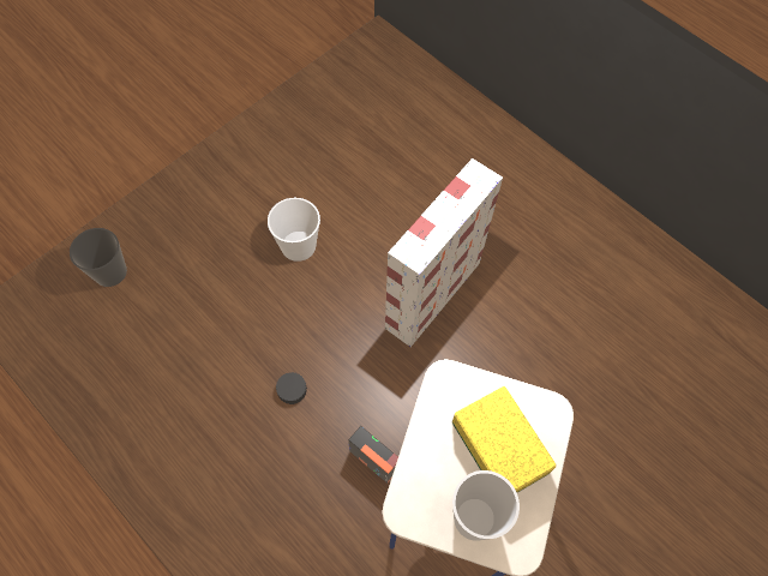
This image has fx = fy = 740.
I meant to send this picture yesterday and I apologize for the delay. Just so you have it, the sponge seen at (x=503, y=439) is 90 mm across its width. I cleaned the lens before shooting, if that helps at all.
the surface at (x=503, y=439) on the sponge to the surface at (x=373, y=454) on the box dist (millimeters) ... 352
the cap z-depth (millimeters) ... 1426
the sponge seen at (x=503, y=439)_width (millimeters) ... 90
